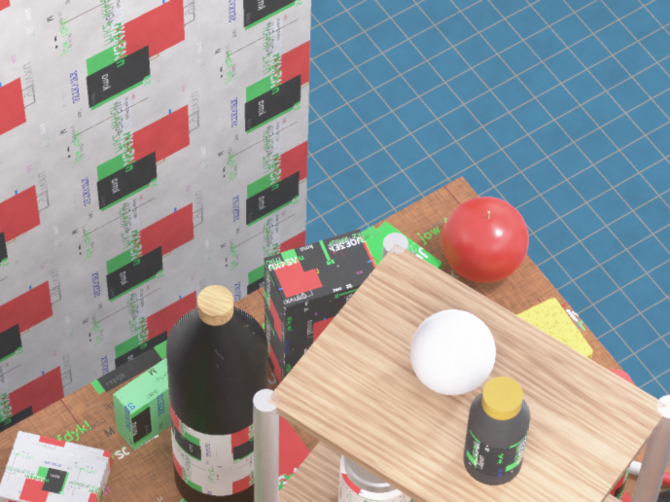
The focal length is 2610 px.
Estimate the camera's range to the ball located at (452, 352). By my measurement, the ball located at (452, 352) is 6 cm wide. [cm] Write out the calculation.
Actual span = 6.0 cm (given)
Edge pixels: (410, 352), (494, 352)
Span in pixels = 494 - 410 = 84 px
Depth = focal length × actual span / span in pixels = 2610 × 6.0 / 84 = 186.4 cm
